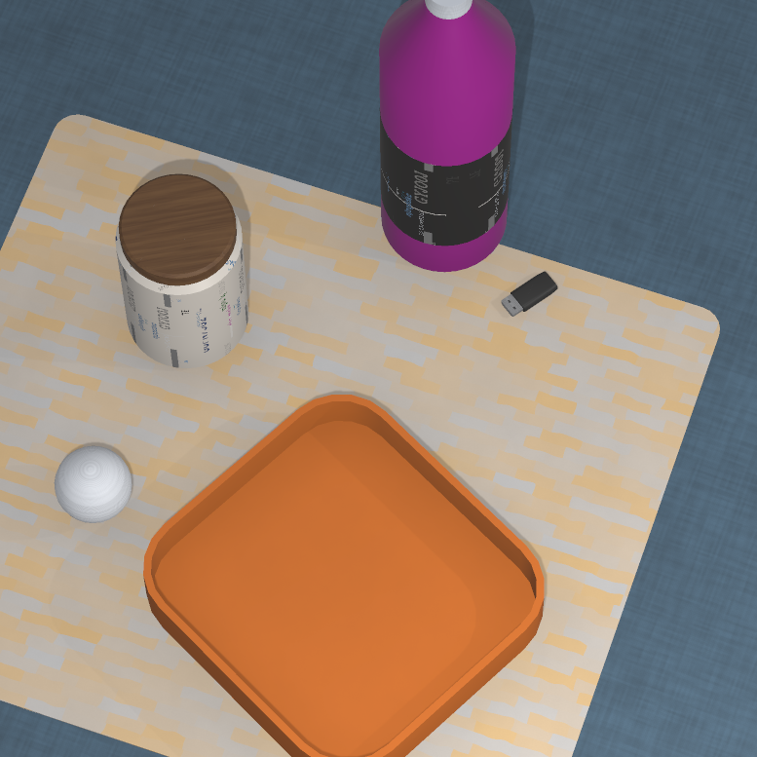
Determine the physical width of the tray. 22 cm.
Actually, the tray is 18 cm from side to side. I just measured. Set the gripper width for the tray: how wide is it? 18 cm.
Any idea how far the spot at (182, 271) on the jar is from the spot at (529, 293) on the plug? 22 cm.
